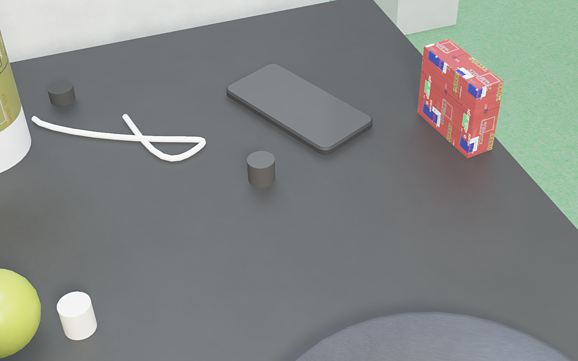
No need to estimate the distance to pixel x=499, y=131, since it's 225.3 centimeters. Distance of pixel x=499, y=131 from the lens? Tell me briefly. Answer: Based on your figure, 225.3 centimeters.
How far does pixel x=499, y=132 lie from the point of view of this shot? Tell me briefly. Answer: It's 225.2 centimeters away.
